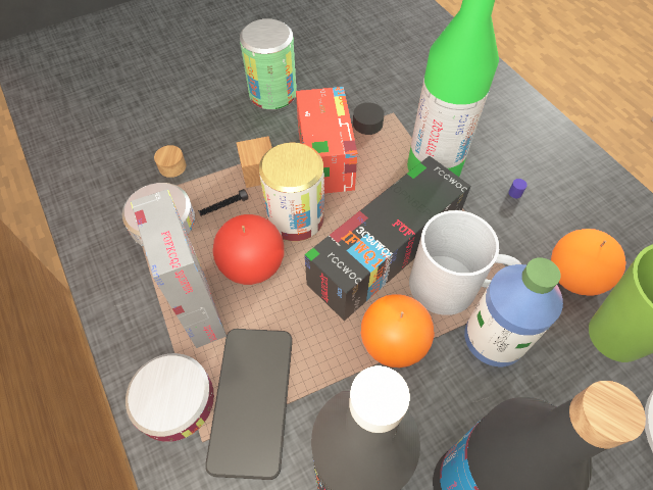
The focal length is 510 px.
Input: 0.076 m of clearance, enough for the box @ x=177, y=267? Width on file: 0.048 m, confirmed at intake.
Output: yes
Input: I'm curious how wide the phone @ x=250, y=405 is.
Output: around 0.091 m
